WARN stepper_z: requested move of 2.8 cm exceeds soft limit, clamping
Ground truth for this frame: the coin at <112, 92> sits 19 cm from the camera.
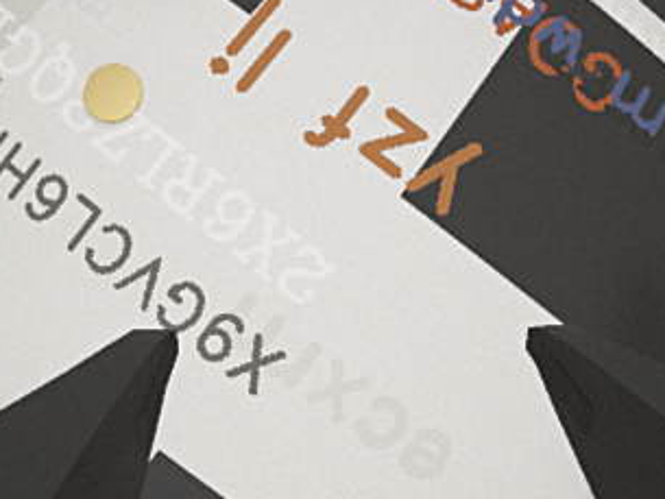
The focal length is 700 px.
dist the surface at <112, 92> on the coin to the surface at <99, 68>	0.9 cm.
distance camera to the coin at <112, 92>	19 cm.
